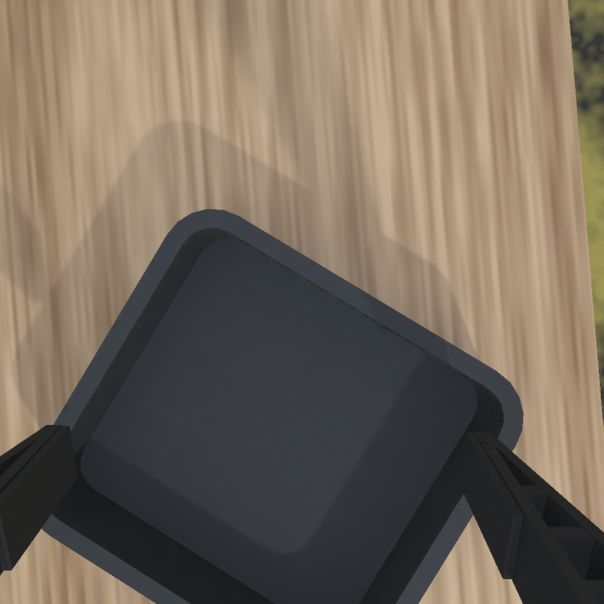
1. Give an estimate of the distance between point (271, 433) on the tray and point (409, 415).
About 4.9 centimeters.
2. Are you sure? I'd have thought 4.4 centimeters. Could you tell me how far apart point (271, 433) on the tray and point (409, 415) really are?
approx 4.9 centimeters
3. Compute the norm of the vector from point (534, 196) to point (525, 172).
I'd say 0.9 centimeters.
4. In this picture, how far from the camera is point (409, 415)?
16.7 centimeters or so.
